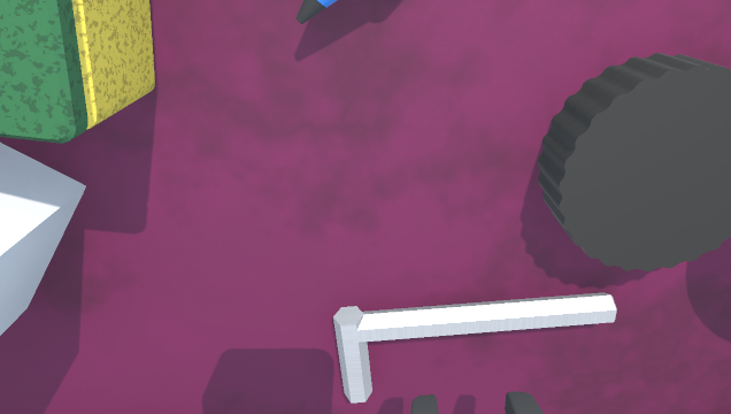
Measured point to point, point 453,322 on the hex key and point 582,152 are 62mm apart.
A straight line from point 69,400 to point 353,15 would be 156mm long.
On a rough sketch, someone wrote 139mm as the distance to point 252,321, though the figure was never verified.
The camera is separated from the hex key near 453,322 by 138mm.
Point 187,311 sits 146mm from the camera.
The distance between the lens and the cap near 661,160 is 106mm.
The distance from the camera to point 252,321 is 148mm.
